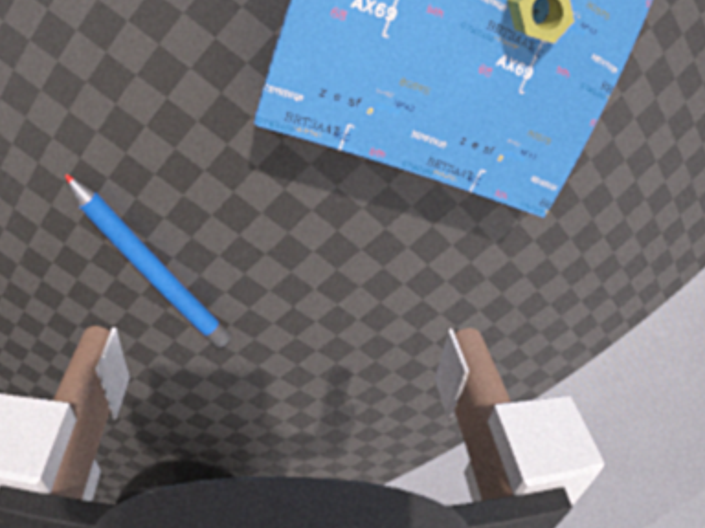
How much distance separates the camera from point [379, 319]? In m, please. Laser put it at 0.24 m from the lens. The range from the camera to point [379, 319] is 0.24 m.
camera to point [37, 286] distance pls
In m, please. Relative to the camera, point [37, 286] sits at a depth of 0.207 m.
